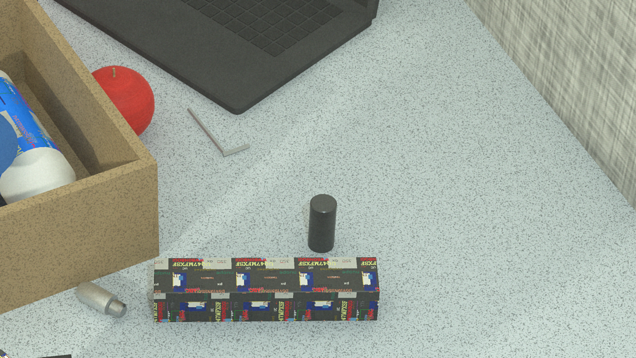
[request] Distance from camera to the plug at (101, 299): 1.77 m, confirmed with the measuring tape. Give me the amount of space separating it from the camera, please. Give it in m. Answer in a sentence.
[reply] The range from the camera to the plug at (101, 299) is 1.77 meters.
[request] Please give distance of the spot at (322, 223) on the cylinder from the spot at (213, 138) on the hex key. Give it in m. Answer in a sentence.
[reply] A string stretched from the spot at (322, 223) on the cylinder to the spot at (213, 138) on the hex key would measure 0.2 meters.
